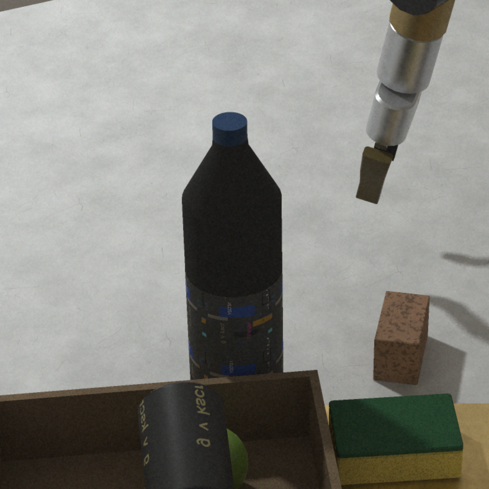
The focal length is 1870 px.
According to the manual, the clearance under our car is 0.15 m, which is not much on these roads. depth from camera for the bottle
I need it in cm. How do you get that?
Real span ~ 8.6 cm
Edges: (184, 247), (281, 242)
Span in pixels = sqrt((281 - 184)**2 + (247 - 242)**2) = 97 px
Distance from the camera = focal length * real span / span in pixels = 1870 * 8.6 / 97 = 165.8 cm
